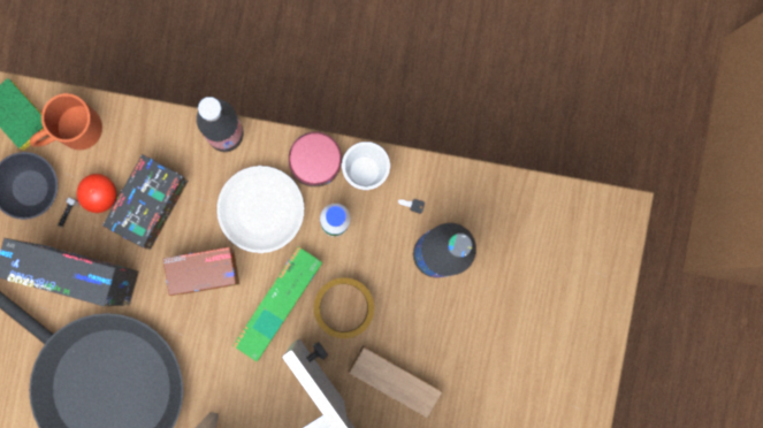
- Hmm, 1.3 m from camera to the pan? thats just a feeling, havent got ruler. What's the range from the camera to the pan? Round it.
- about 1.7 m
